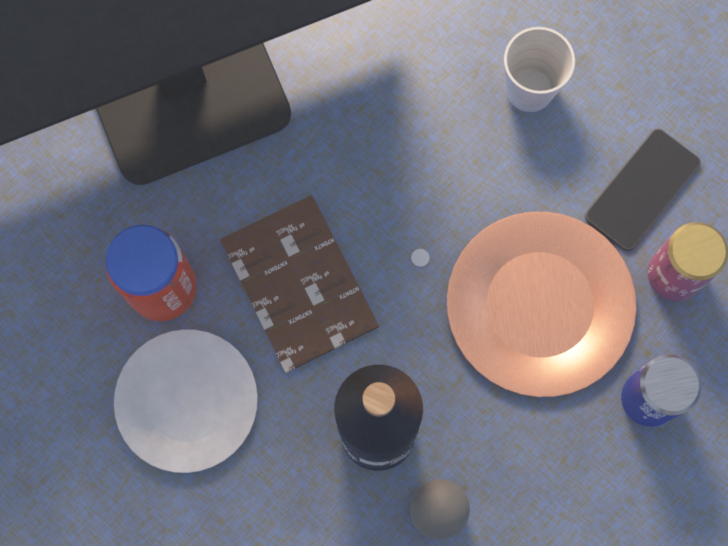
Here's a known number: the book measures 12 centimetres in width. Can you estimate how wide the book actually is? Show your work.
Real size ≈ 12.0 cm, as given
So the width is 12.0 cm.
